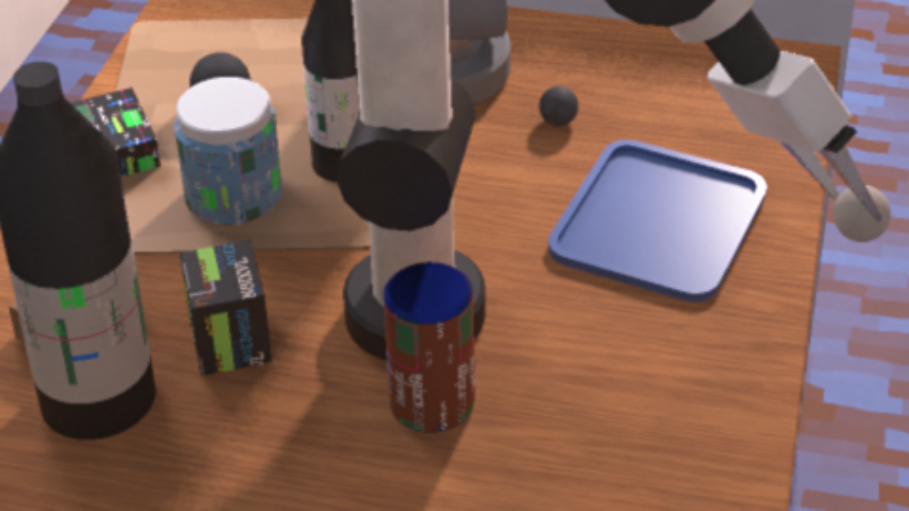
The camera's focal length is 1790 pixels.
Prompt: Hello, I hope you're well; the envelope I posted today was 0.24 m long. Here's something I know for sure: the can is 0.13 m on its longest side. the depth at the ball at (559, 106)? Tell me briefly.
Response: 1.64 m from the camera.

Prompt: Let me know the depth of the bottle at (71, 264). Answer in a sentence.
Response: The depth is 1.25 m.

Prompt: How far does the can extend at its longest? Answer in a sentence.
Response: I'll go with the given 0.13 m.

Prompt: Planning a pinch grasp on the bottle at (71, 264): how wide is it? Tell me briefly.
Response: 0.08 m wide.

